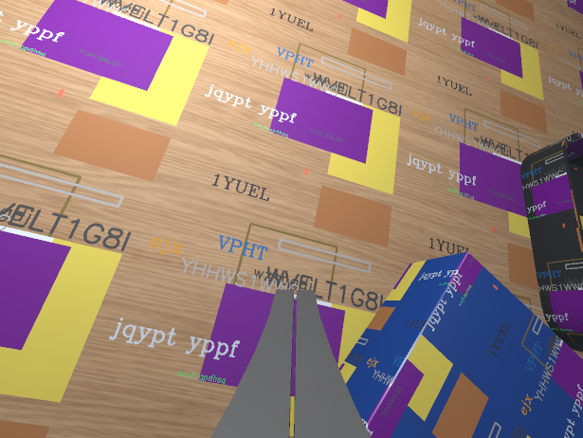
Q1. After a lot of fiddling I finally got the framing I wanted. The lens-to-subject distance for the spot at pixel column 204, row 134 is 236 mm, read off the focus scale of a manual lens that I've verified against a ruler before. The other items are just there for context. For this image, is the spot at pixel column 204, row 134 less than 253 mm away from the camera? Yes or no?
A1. yes

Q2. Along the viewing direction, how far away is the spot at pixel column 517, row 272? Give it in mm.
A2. 272

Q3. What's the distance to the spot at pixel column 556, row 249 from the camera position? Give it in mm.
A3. 264

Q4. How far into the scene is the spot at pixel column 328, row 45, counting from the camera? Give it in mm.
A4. 300

